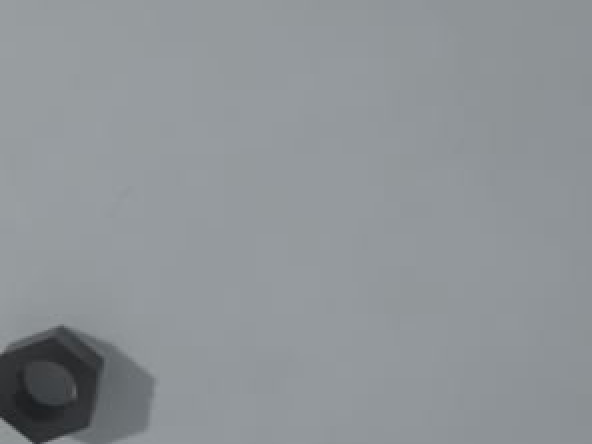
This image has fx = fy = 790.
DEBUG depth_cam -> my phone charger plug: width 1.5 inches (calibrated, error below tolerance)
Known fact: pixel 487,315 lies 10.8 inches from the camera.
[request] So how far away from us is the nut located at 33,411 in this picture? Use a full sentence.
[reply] The depth of the nut located at 33,411 is 9.8 inches.
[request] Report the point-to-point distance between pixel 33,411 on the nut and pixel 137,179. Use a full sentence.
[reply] Measured point to point, pixel 33,411 on the nut and pixel 137,179 are 3.3 inches apart.
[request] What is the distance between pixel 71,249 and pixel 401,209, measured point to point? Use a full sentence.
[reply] As the crow flies, pixel 71,249 to pixel 401,209 is 4.3 inches.
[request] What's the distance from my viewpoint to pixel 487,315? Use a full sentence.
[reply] The distance between the lens and pixel 487,315 is 10.8 inches.
